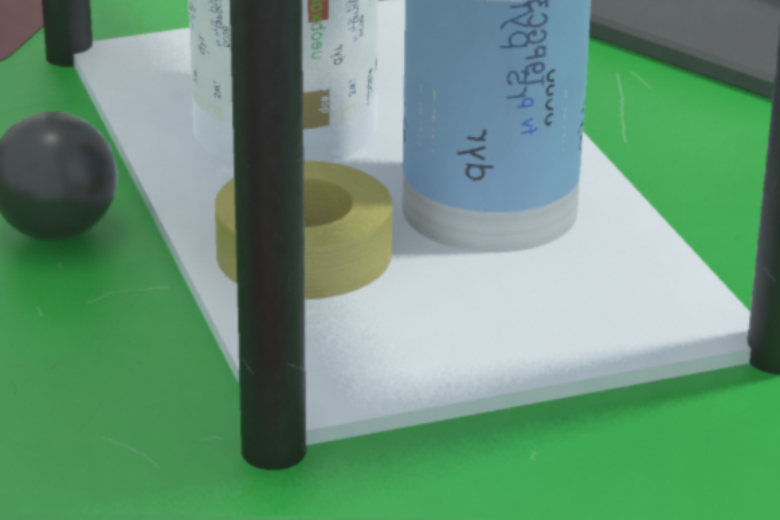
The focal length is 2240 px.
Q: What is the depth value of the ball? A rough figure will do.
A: Depth: 72 cm.
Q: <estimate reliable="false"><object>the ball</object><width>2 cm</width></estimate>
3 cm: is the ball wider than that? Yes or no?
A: yes
